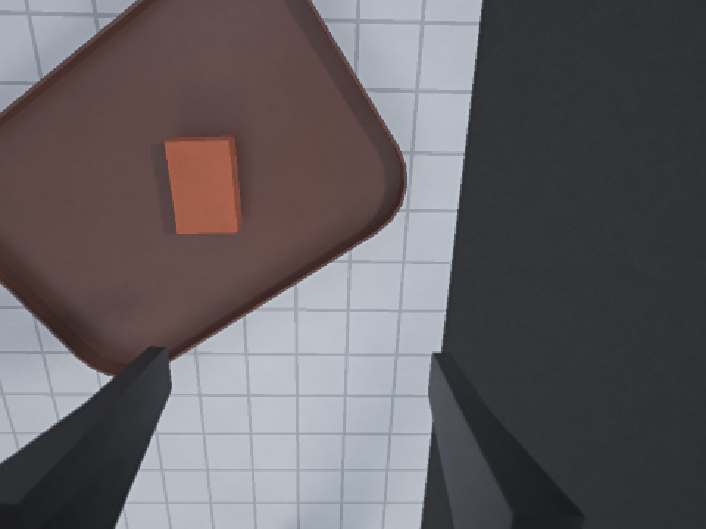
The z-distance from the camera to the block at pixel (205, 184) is 307 mm.
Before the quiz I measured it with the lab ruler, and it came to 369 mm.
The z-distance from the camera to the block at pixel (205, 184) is 369 mm.
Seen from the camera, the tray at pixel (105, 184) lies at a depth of 389 mm.
